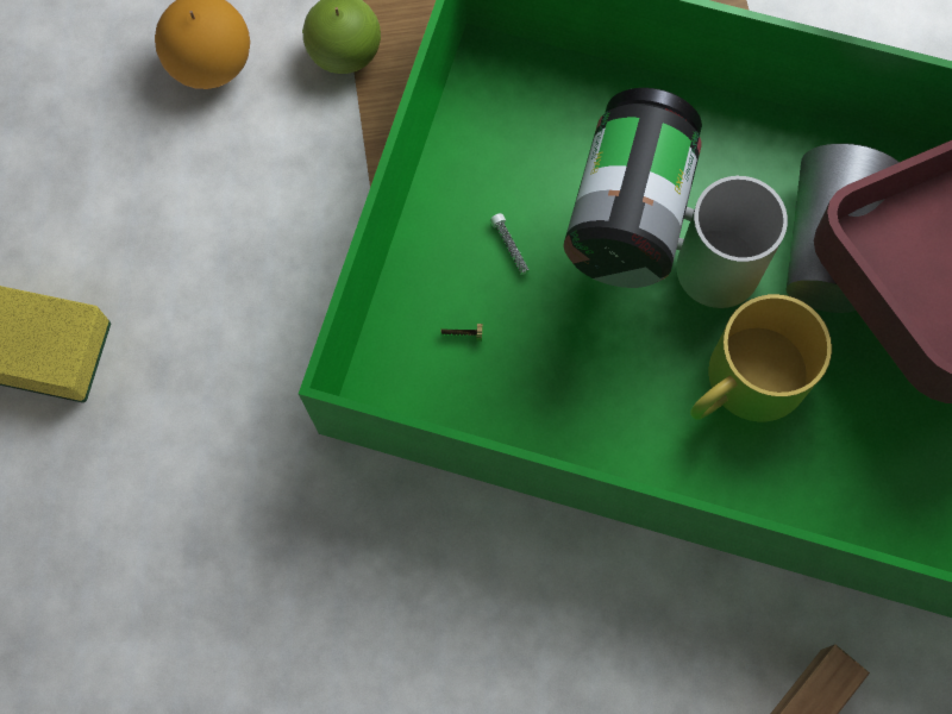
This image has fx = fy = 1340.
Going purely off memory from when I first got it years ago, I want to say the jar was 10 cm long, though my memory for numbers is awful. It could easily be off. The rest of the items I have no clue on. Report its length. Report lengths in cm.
About 14.9 cm
